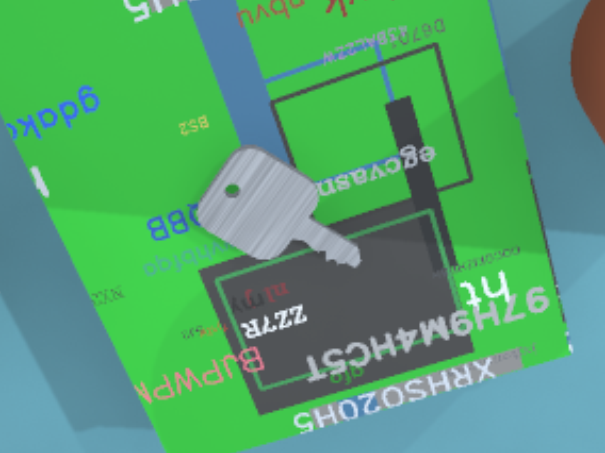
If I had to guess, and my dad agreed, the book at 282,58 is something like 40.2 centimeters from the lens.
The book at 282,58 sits 22.6 centimeters from the camera.
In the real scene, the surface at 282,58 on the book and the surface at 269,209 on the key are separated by 3.9 centimeters, point to point.
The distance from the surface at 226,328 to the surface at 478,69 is 9.6 centimeters.
